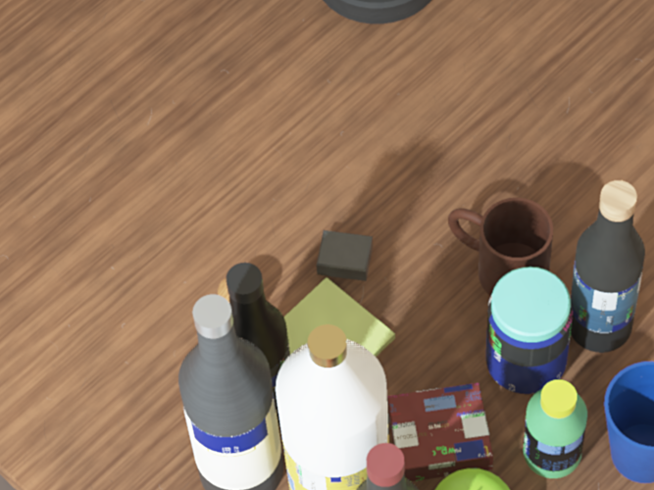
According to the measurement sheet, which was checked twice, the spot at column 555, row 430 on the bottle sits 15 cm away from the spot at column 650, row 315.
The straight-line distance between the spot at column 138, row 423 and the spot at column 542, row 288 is 28 cm.
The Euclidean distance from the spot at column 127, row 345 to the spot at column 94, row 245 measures 8 cm.
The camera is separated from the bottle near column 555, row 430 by 135 cm.
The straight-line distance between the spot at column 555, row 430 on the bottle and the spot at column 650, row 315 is 15 cm.
